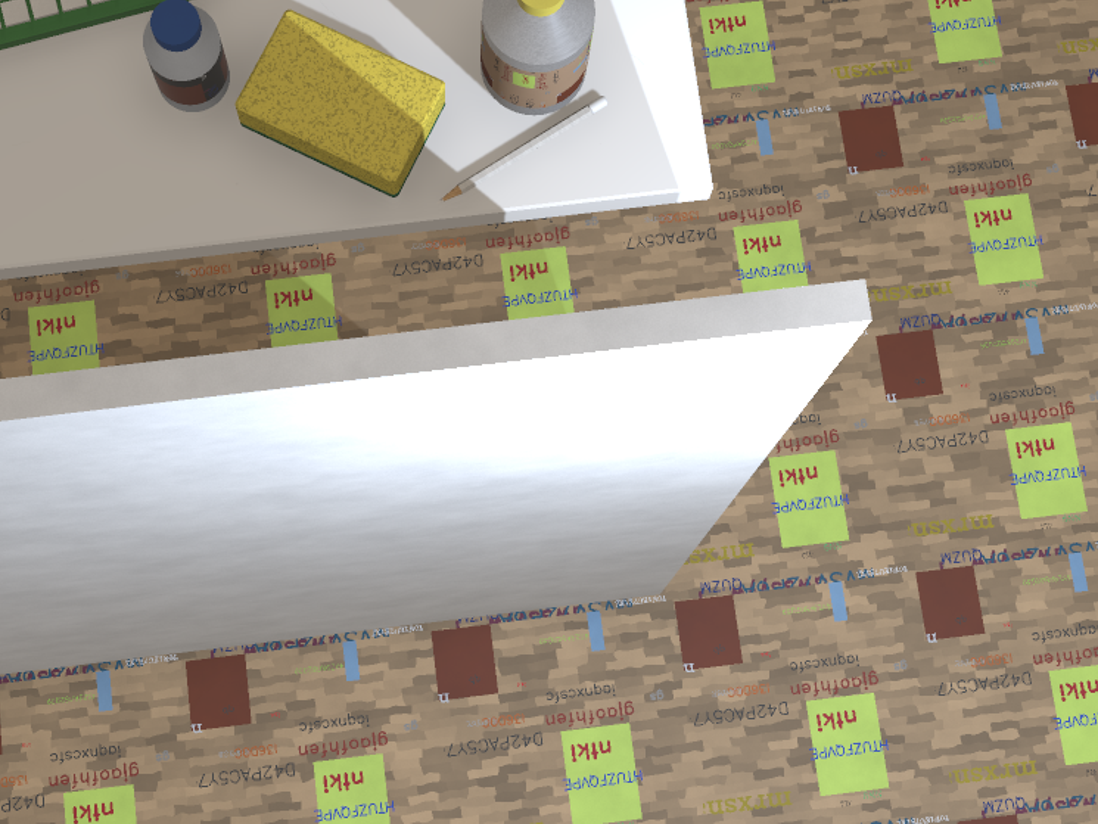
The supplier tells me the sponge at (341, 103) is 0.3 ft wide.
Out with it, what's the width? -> 0.3 ft
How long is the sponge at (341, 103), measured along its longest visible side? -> 0.4 ft
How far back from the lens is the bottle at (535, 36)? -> 5.2 ft
